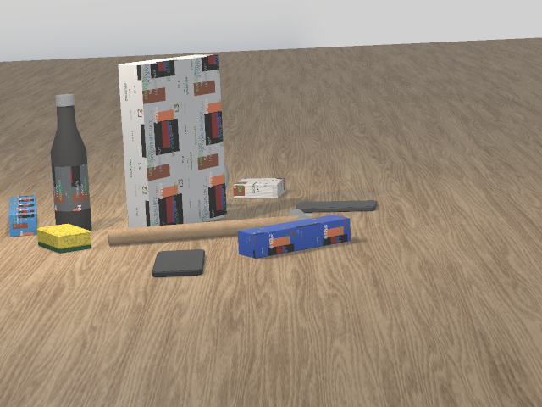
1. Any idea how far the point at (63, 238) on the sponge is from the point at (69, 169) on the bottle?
17 centimeters
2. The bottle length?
22 centimeters
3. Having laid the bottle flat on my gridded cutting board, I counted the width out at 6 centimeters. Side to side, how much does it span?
6 centimeters
